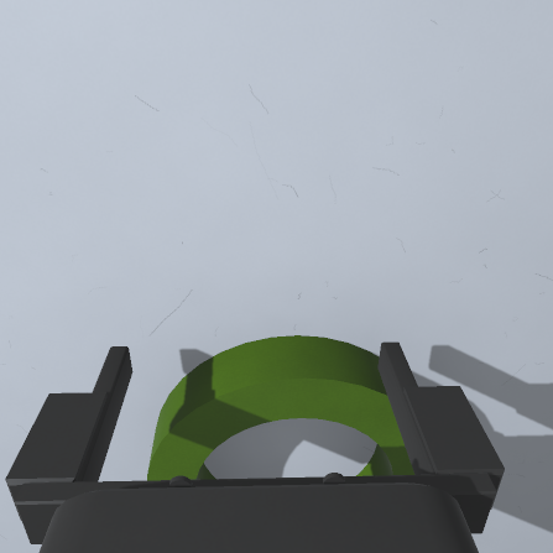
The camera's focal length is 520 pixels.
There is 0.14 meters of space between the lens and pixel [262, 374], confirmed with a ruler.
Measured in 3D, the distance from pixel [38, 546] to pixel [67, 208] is 0.15 meters.
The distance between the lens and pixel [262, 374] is 0.14 meters.
